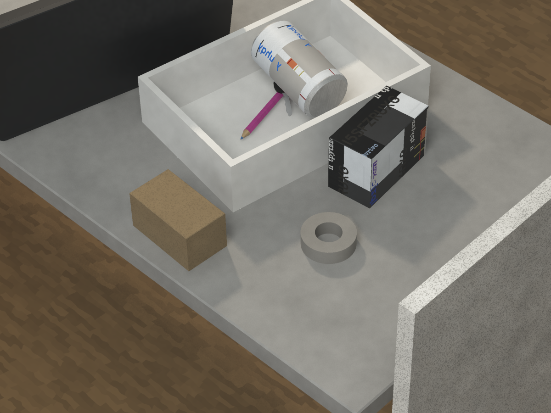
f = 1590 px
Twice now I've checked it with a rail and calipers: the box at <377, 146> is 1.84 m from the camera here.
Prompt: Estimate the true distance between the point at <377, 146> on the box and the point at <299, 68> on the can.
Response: 0.16 m.

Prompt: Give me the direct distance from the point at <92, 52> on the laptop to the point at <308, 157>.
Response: 0.29 m.

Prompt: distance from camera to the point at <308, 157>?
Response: 1.91 m.

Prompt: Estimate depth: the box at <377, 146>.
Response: 1.84 m.

